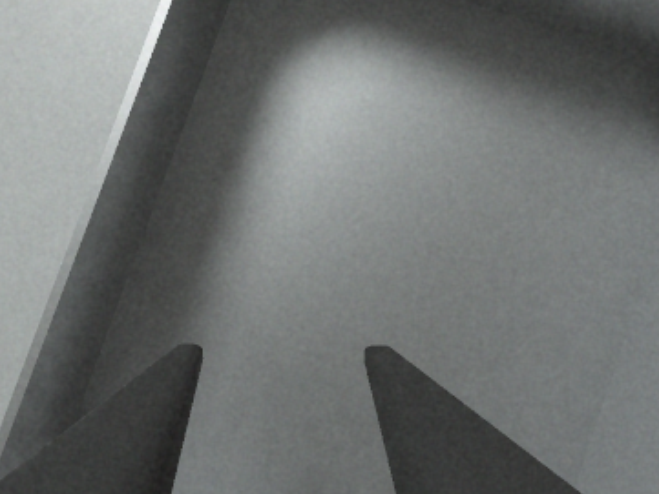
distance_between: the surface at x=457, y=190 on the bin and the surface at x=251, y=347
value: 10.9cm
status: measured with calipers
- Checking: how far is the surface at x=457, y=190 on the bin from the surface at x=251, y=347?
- 10.9cm
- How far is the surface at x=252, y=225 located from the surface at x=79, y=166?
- 8cm
